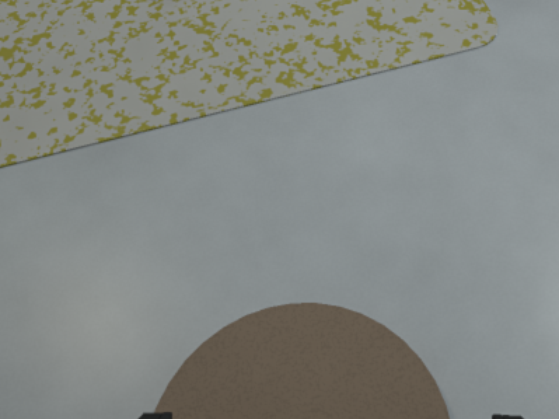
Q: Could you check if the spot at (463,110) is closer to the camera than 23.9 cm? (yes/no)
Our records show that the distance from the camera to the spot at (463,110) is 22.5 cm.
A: yes
